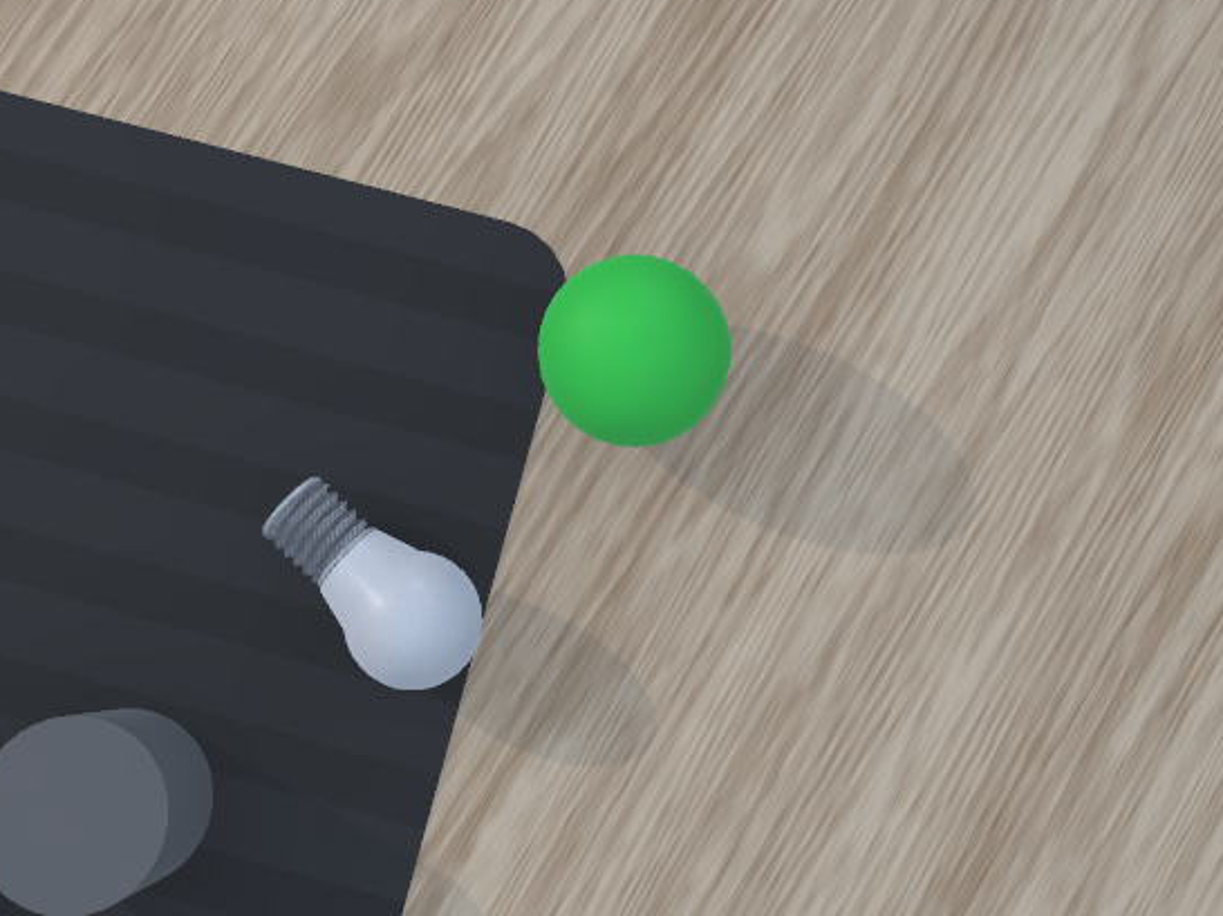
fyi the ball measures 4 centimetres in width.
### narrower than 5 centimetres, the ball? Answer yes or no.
yes

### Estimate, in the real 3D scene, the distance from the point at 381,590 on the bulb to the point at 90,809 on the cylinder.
approx. 7 centimetres

